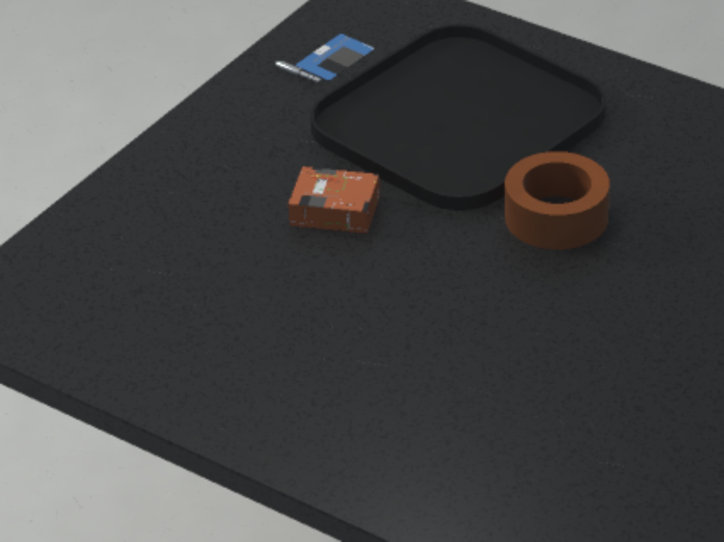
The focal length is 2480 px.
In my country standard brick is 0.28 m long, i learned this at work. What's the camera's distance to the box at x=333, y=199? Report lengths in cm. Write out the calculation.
Actual span: about 9.4 cm
Edges: (292, 195), (376, 204)
Apparent span = sqrt((376 - 292)^2 + (204 - 195)^2) = 84 px
Depth = focal length * actual span / apparent span = 2480 * 9.4 / 84 = 277.5 cm
